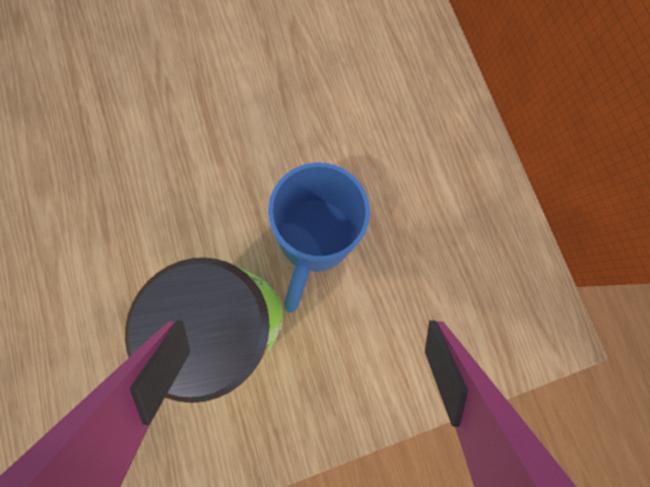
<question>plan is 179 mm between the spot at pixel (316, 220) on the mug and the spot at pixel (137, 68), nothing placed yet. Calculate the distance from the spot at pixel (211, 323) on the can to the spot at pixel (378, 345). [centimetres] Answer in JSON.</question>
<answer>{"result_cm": 15.8}</answer>
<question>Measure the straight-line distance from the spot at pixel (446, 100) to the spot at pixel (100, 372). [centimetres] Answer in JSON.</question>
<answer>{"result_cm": 39.6}</answer>
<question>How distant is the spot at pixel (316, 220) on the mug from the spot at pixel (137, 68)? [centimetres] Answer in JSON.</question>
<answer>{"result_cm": 22.7}</answer>
